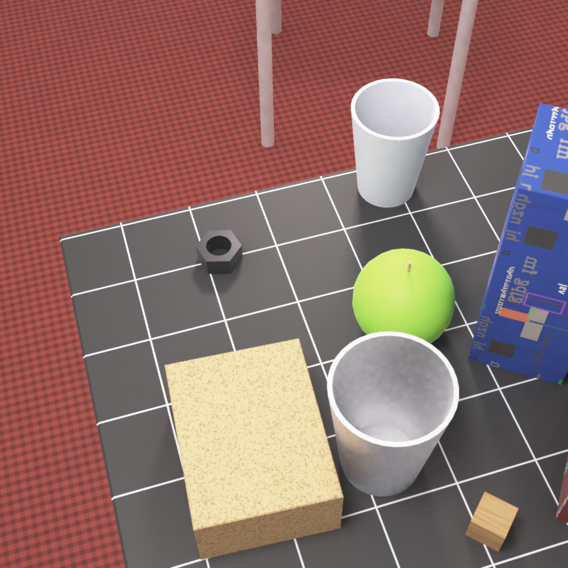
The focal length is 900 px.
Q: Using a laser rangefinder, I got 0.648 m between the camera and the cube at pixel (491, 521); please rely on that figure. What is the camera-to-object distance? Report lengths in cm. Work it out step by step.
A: Distance from the camera = 64.8 cm (from the question)
Answer: 64.8 cm
